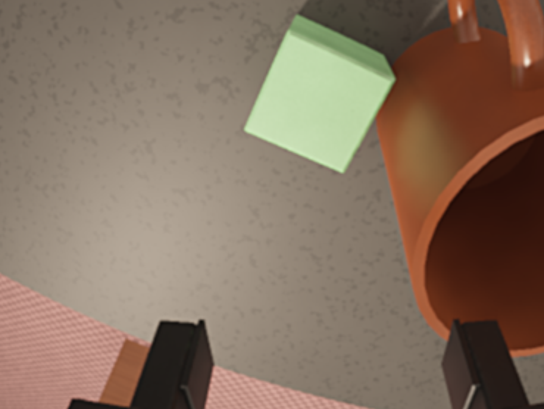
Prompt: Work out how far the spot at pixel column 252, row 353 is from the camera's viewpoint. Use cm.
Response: Around 28.6 centimeters.

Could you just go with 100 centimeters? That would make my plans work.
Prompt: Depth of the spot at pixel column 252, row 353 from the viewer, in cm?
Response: Around 28.6 centimeters.

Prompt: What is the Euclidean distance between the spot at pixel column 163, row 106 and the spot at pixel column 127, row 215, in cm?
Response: Around 6.7 centimeters.

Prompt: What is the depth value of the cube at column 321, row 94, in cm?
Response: Around 15.4 centimeters.

